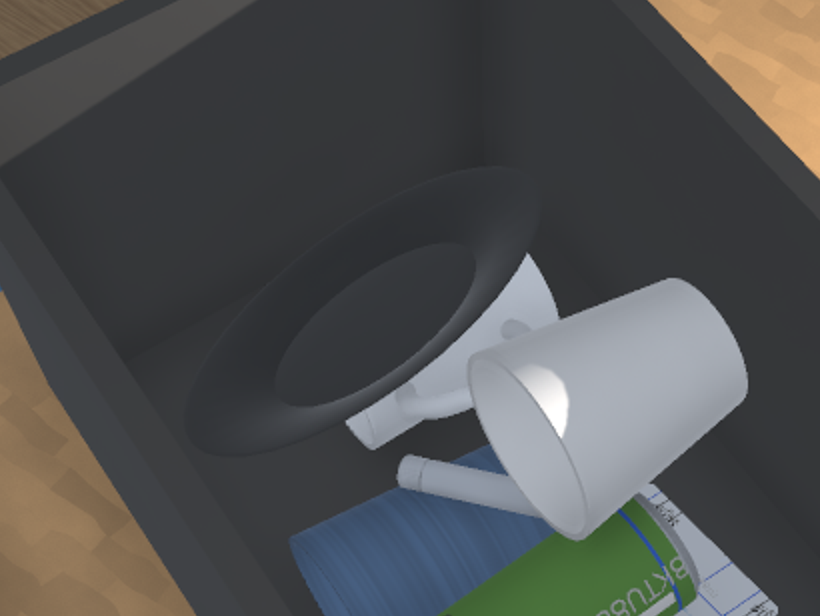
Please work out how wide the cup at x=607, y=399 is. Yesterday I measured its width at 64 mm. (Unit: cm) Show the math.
True size ≈ 6.4 cm (given)
No estimate is needed, so the answer is 6.4 cm.
